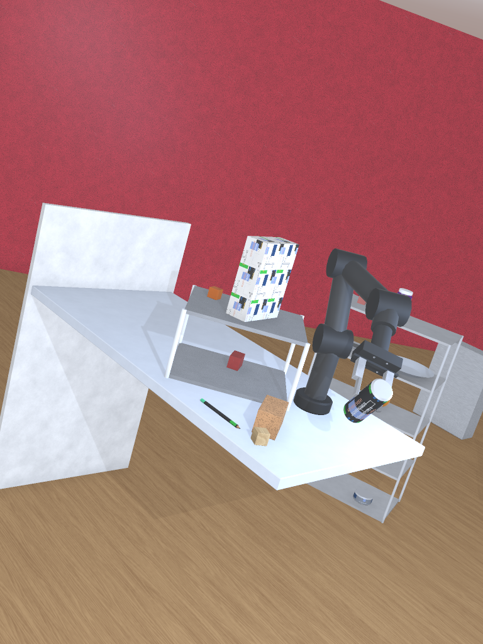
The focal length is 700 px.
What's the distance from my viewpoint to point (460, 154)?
About 5.59 m.

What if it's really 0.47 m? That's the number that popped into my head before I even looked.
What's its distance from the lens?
About 5.59 m.

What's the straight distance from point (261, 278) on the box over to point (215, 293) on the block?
About 0.19 m.

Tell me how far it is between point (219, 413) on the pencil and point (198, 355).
About 0.37 m.

